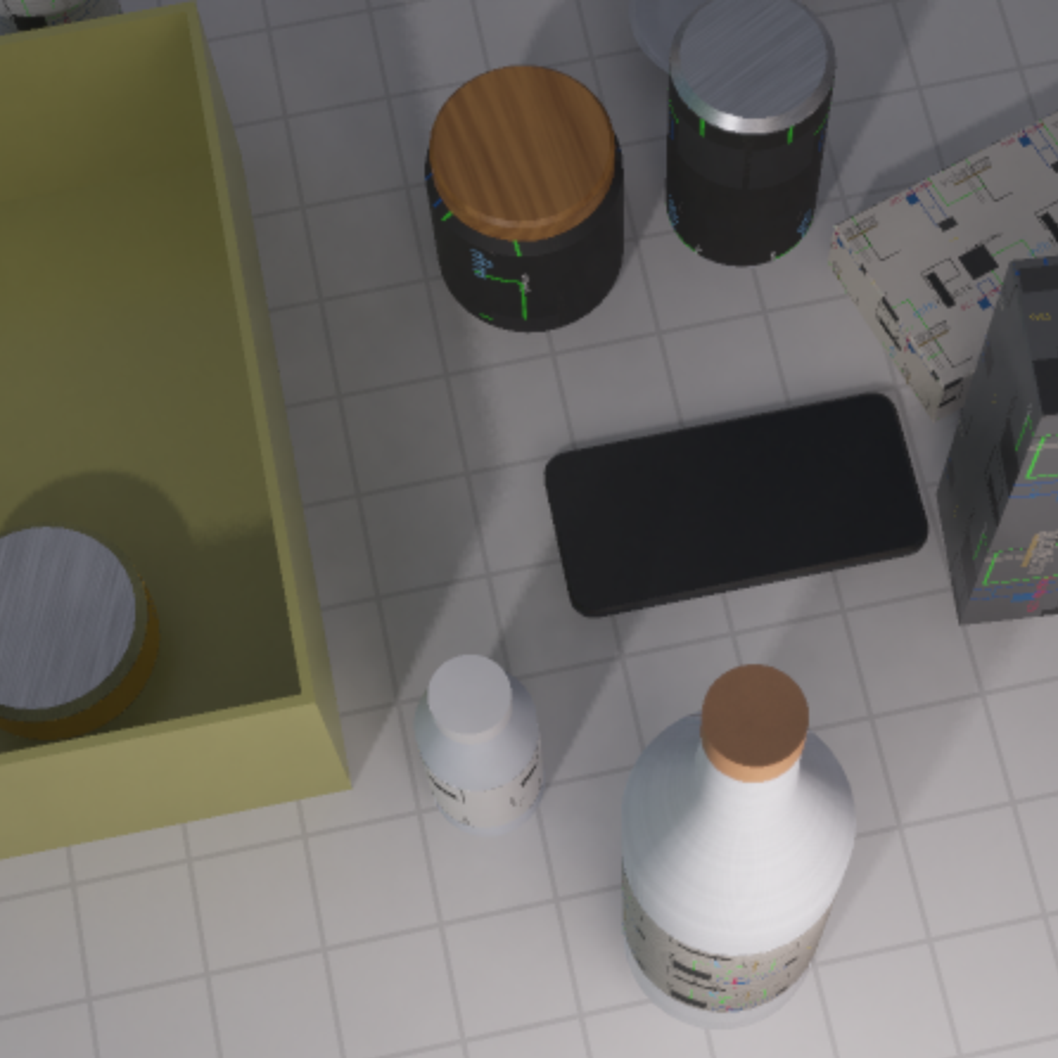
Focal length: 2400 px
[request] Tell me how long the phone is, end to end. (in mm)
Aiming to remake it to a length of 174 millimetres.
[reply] 152 millimetres.
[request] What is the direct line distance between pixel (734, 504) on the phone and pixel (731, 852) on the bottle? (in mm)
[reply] 295 millimetres.
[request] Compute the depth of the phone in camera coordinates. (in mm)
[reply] 1006 millimetres.
